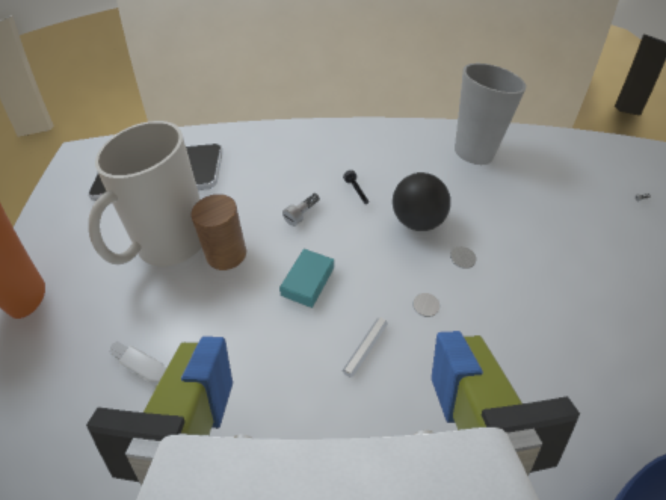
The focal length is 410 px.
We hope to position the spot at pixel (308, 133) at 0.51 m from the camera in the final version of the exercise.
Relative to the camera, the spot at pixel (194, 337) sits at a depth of 0.31 m.
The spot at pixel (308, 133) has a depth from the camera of 0.48 m.
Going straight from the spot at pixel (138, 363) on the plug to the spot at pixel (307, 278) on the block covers 0.15 m.
